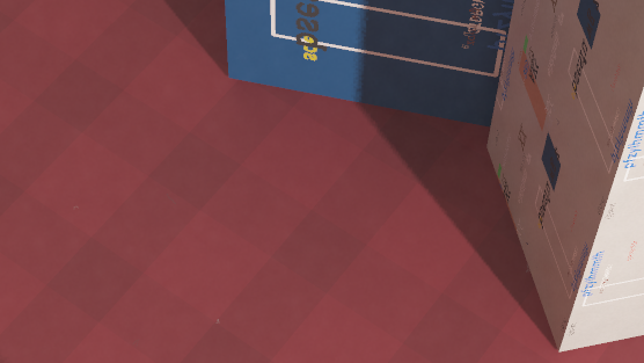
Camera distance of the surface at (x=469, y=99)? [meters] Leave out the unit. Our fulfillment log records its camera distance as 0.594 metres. 0.594
